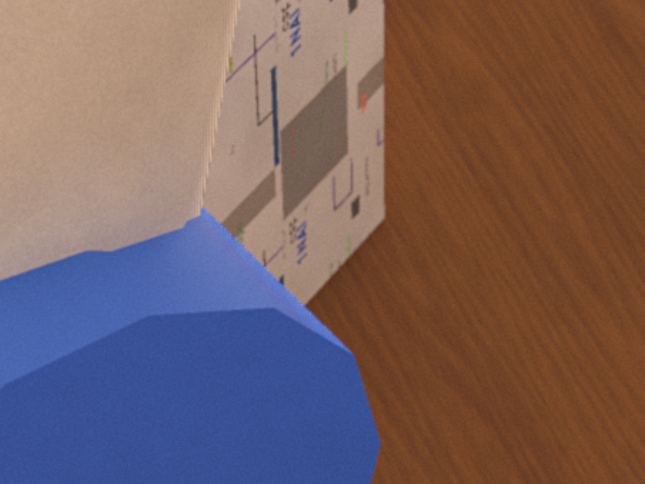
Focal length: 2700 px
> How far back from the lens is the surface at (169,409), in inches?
15.5
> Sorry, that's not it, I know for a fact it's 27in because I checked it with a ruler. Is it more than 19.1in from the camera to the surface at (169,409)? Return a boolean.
true
